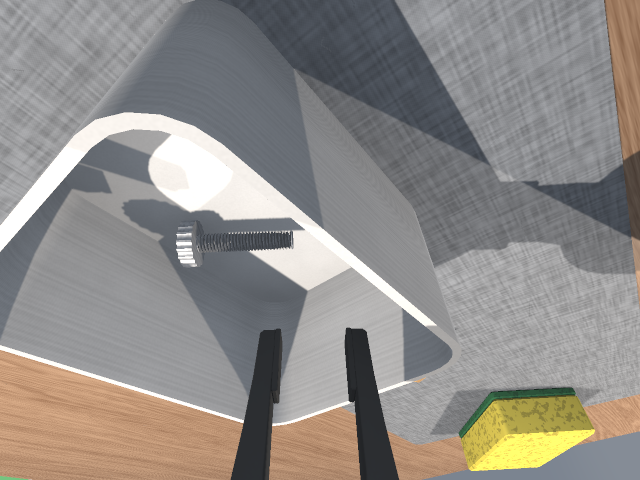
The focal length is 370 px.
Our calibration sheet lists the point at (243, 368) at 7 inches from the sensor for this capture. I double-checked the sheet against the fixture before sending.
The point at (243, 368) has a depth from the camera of 7 inches.
